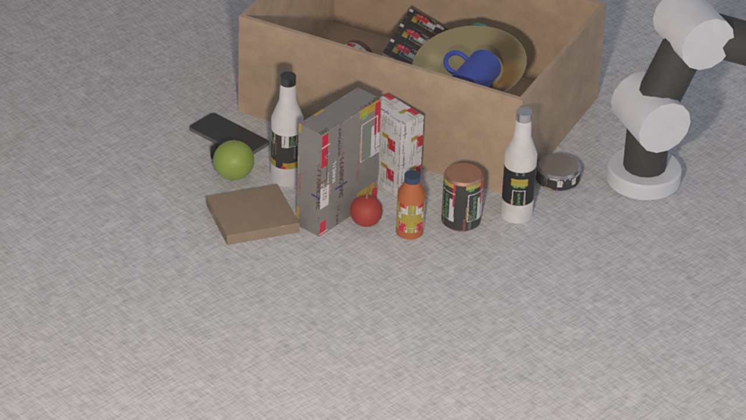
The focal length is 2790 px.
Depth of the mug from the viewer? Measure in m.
5.3 metres
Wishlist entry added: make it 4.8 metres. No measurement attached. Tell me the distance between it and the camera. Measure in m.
5.3 metres
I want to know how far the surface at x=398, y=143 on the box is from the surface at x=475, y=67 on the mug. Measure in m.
0.2 metres
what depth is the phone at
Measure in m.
5.4 metres
